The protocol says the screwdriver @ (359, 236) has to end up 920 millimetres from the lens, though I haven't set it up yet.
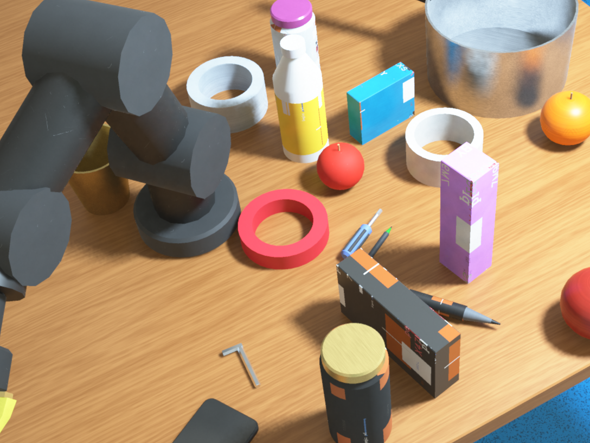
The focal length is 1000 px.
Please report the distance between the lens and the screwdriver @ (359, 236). The camera is separated from the screwdriver @ (359, 236) by 1212 millimetres.
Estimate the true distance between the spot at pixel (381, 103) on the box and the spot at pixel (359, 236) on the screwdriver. Taking depth into account, the spot at pixel (381, 103) on the box and the spot at pixel (359, 236) on the screwdriver are 201 millimetres apart.
